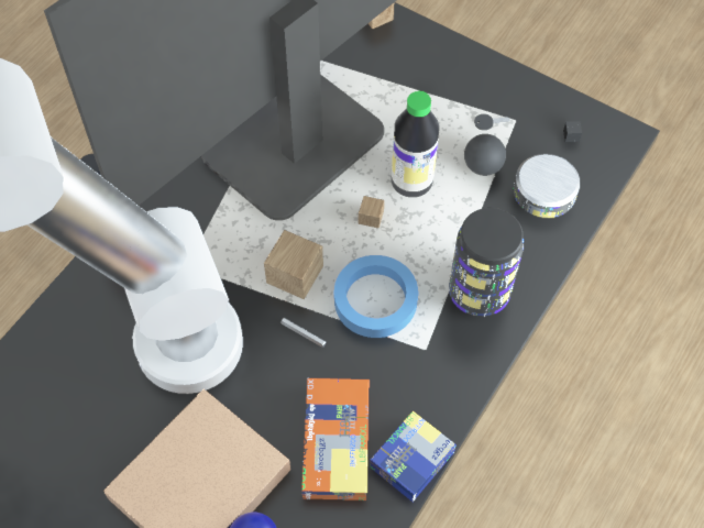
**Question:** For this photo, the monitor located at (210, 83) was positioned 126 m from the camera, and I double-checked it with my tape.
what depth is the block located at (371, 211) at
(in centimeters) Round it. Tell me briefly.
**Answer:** Approximately 143 centimetres.

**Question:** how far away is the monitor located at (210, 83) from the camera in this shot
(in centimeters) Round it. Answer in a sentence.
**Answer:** That 126 m doesn't fit this picture. I'd estimate 126 centimetres.

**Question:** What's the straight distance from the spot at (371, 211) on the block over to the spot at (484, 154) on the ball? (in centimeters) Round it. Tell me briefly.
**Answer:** Just about 17 centimetres.

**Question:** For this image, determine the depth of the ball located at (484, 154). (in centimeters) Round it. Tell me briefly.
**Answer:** 145 centimetres or so.

